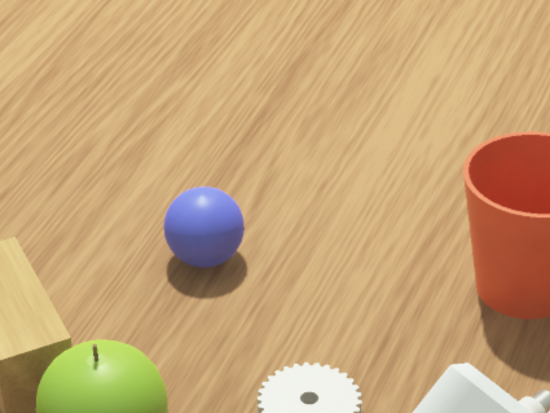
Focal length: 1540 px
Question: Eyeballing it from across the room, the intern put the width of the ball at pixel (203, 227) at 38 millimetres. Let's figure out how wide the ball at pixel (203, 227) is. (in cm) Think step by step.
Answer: Depth ~ 93.2 cm
Opposite edges: (176, 199), (232, 255)
Size in pixels = sqrt((232 - 176)**2 + (255 - 199)**2) = 79 px
True size = depth * size in pixels / focal length = 93.2 * 79 / 1540 = 4.8 cm
